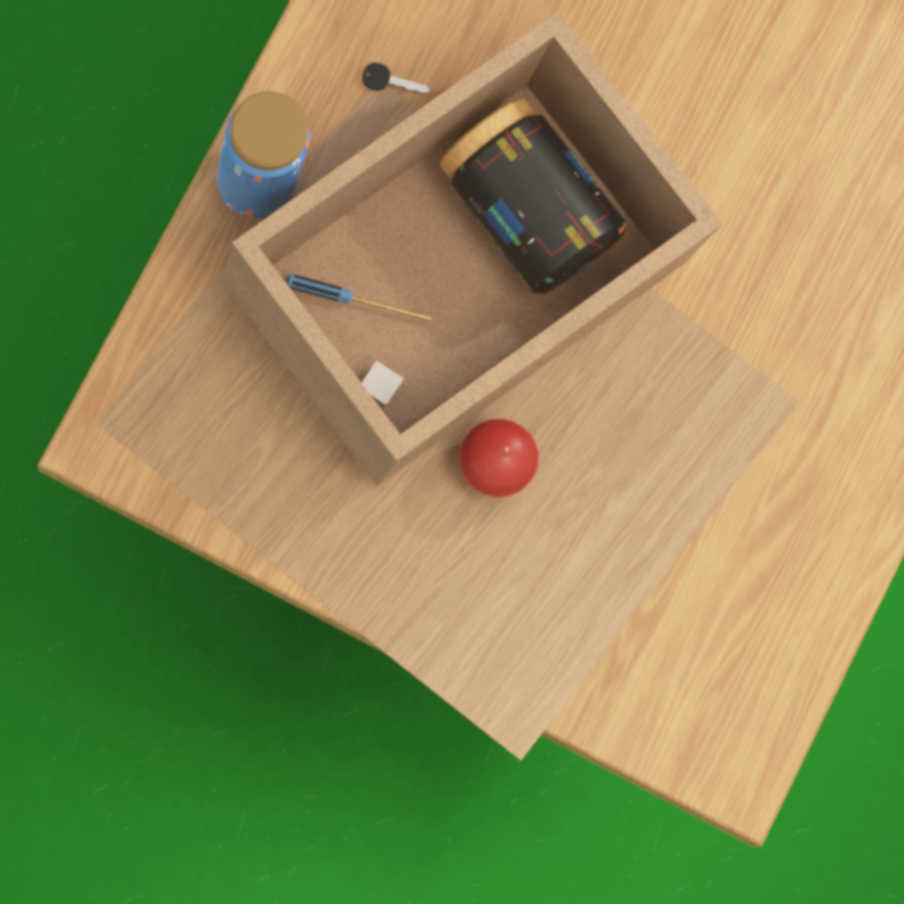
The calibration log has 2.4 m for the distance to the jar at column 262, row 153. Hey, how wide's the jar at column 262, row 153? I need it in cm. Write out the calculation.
Distance = 240.0 cm, as given
Opposite edges: (223, 144), (302, 164)
Apparent size = √((302 − 223)² + (164 − 144)²) = 81 px
Focal length ≈ 2570 px
True size = distance × apparent size ÷ focal length = 240.0 × 81 ÷ 2570 = 7.6 cm
